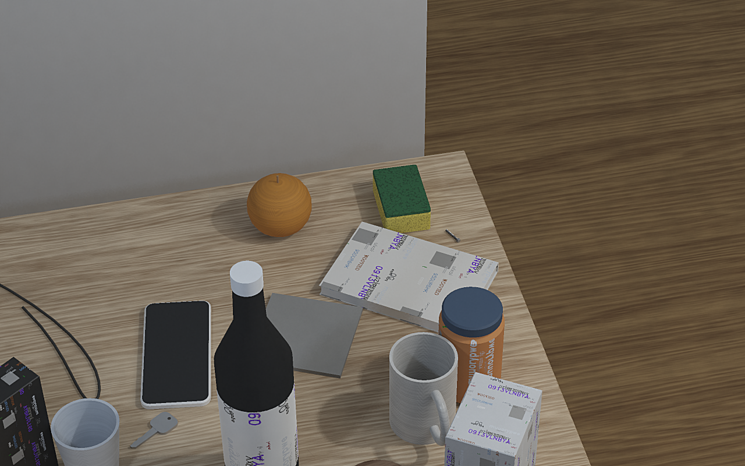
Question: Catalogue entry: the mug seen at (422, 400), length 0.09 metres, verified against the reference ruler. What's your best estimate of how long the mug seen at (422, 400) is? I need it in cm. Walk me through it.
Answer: True size ≈ 9.0 cm, as given
There's nothing to calculate: the length is 9.0 cm.
